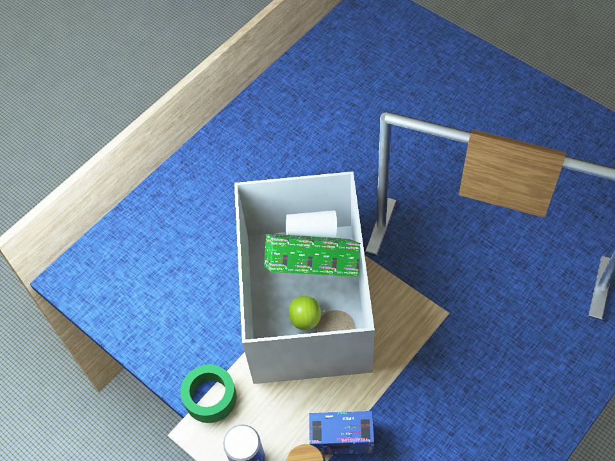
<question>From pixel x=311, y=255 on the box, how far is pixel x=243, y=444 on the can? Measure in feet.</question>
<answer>around 1.3 feet</answer>
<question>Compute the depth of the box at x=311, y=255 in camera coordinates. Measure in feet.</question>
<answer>around 6 feet</answer>
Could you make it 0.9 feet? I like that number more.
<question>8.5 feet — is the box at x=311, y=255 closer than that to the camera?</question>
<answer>yes</answer>
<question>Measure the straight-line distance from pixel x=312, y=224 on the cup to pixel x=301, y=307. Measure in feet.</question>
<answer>around 0.6 feet</answer>
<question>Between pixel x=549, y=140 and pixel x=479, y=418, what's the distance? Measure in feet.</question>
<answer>around 2.5 feet</answer>
